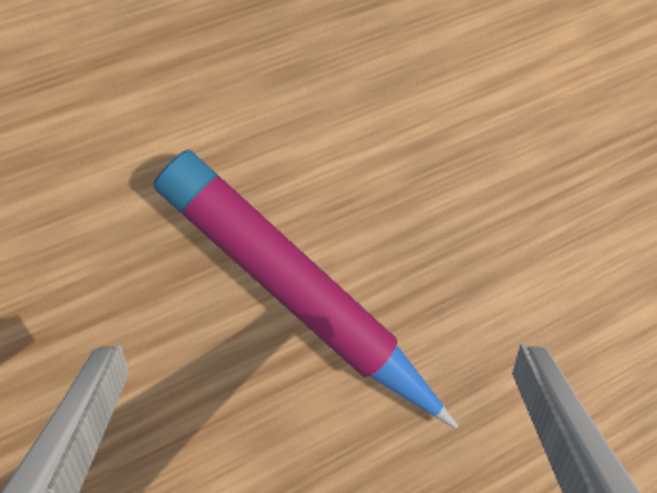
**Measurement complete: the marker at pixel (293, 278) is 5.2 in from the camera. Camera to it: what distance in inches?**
5.2

